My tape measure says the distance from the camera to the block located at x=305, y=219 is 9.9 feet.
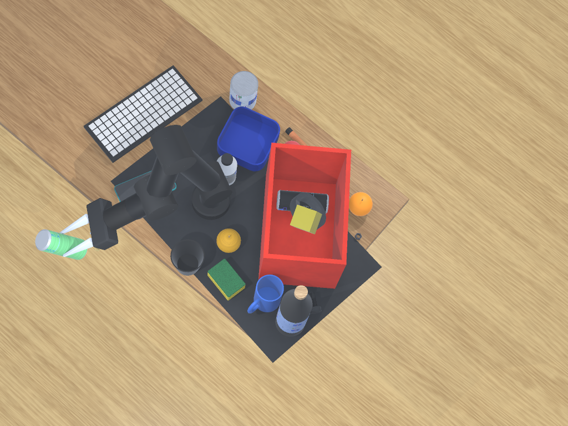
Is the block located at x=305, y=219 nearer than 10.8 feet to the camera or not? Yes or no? yes
